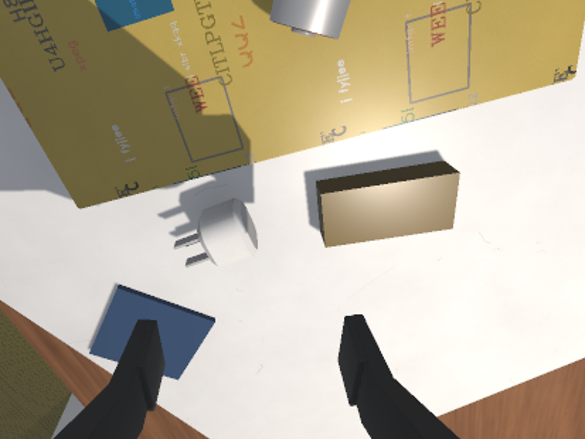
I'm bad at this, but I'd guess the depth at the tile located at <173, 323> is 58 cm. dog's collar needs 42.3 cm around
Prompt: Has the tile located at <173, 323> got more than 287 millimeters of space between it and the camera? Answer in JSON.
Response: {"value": false}

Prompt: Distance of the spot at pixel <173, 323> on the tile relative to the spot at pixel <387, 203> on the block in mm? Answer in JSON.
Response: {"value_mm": 155}

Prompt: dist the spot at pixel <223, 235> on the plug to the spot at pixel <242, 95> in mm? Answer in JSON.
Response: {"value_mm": 65}

